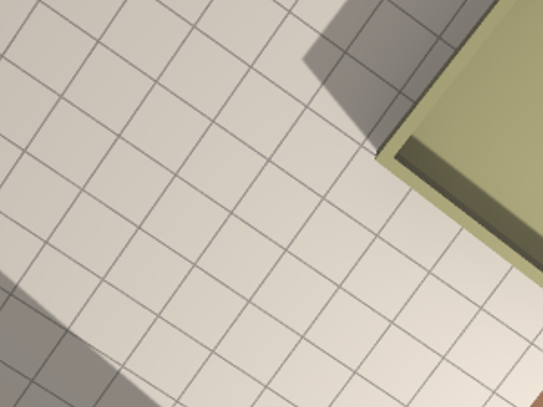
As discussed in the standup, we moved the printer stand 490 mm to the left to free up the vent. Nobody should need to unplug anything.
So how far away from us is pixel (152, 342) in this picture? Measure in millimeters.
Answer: 347 mm
